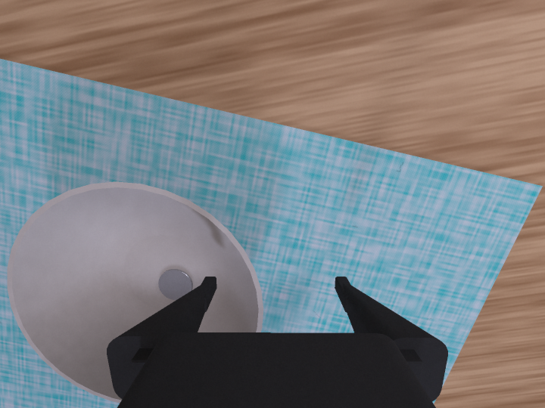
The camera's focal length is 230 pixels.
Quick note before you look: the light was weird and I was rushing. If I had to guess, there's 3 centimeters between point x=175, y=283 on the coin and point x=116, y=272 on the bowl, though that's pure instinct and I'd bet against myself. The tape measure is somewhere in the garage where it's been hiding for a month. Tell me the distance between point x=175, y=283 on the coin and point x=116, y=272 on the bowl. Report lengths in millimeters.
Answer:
46 mm
